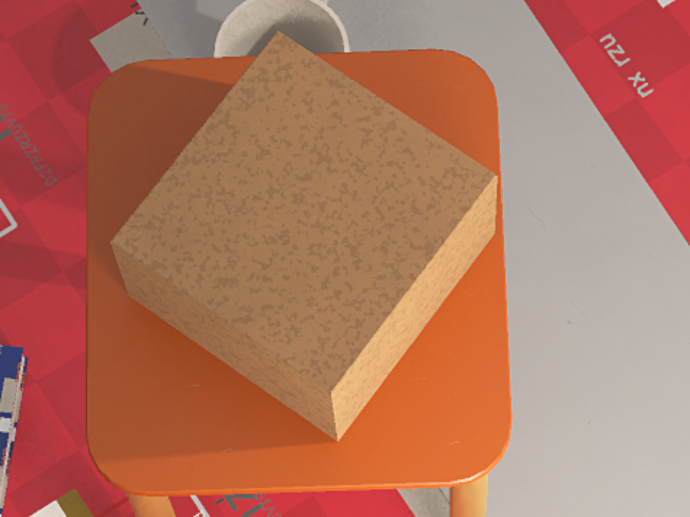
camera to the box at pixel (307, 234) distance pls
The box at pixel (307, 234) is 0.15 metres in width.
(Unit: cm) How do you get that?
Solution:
Real size = 15.0 cm (as stated)
Edges: (189, 142), (428, 322)
Size in pixels = √((428 − 189)² + (322 − 142)²) = 299 px
Focal length ≈ 2790 px
Depth = focal length × real size ÷ size in pixels = 2790 × 15.0 ÷ 299 = 140.0 cm
